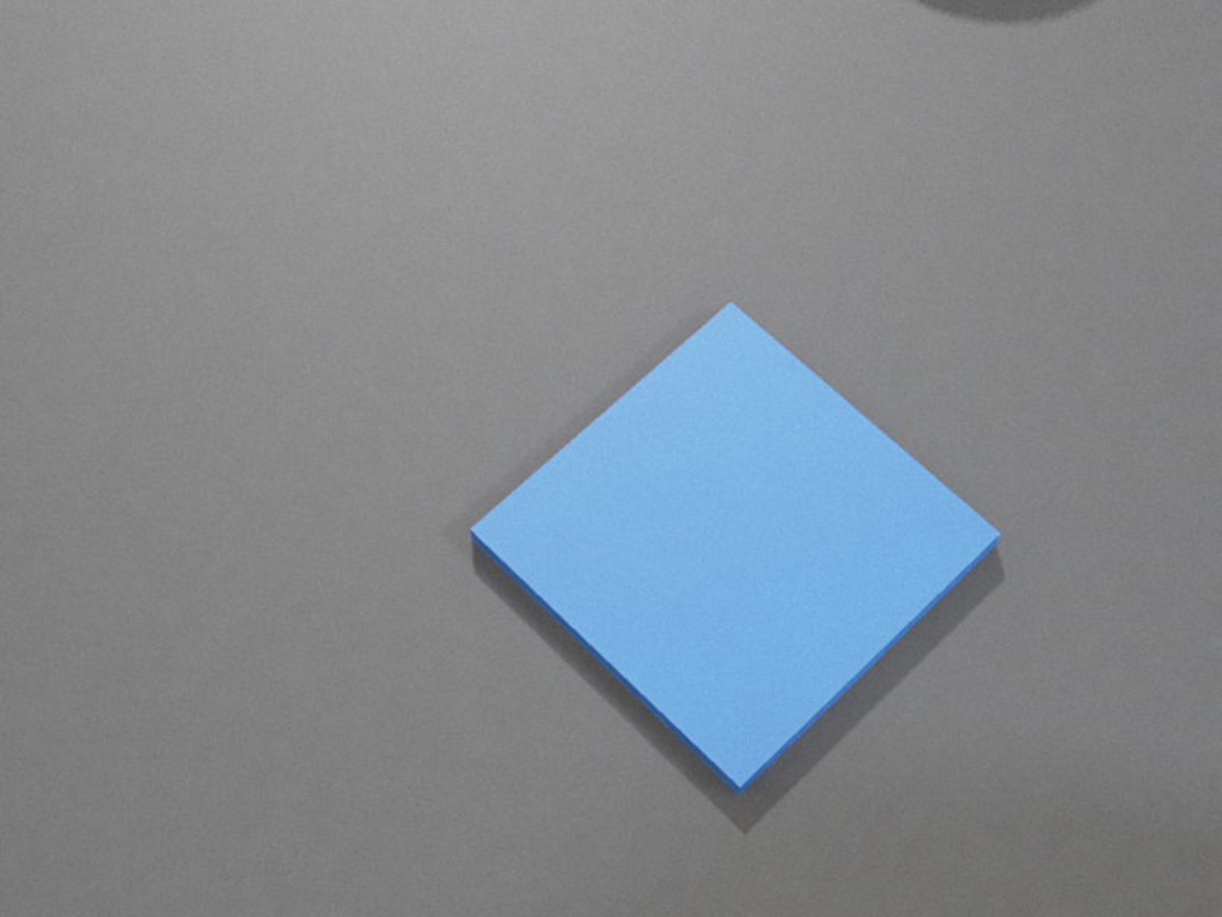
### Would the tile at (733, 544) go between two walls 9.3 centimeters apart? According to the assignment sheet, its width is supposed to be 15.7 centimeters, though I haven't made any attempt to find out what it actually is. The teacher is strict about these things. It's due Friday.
Yes

